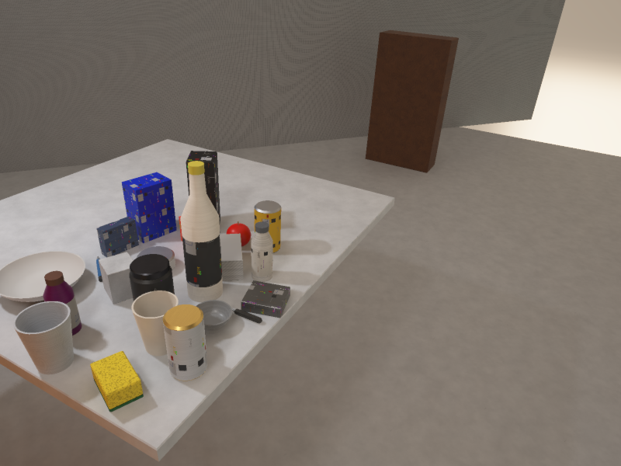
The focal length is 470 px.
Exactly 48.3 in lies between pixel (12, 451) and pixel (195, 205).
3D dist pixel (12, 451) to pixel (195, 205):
48.3 in
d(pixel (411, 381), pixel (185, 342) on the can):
51.9 in
